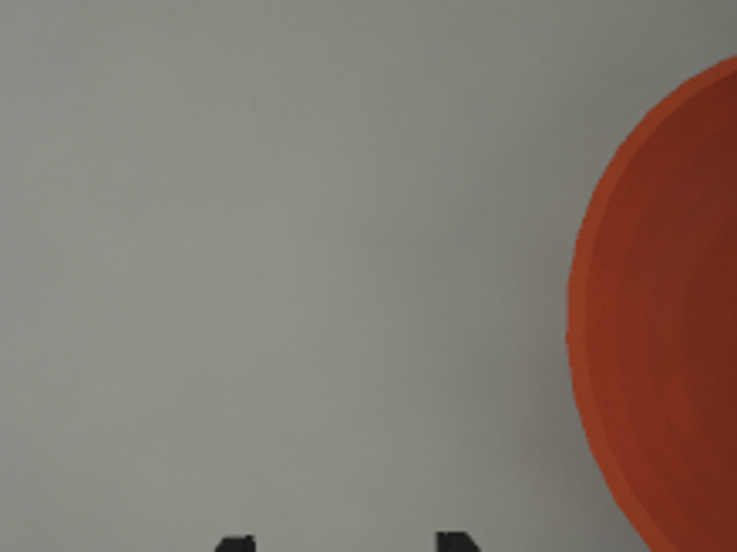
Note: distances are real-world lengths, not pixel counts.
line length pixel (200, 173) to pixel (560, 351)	3.9 inches
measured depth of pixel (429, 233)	6.3 inches
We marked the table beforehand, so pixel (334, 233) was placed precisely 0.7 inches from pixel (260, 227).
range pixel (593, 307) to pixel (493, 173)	1.8 inches
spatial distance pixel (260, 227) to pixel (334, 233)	0.7 inches
